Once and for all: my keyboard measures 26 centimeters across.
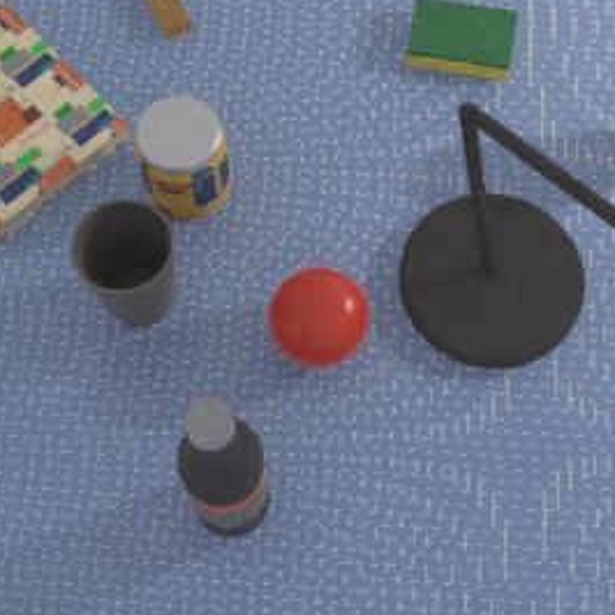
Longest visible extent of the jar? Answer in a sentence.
The longest visible dimension of the jar is 10.4 centimeters.
